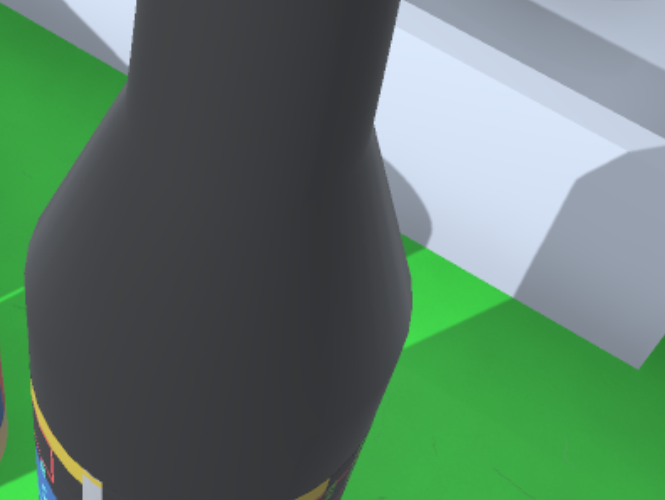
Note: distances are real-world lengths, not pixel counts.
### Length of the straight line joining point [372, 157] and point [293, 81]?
3 centimetres

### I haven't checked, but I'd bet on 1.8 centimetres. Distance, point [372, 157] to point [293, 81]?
3 centimetres

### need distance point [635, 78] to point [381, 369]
27.2 centimetres

